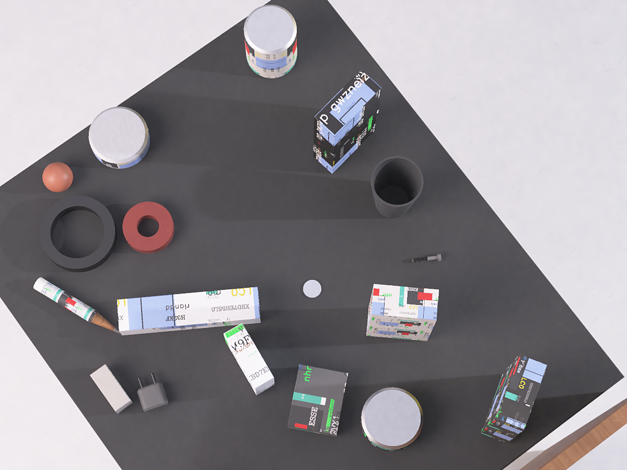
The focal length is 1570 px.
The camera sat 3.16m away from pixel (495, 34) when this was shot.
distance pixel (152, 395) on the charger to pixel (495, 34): 1.36m
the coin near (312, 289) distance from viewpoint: 2.15m
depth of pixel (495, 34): 3.16m
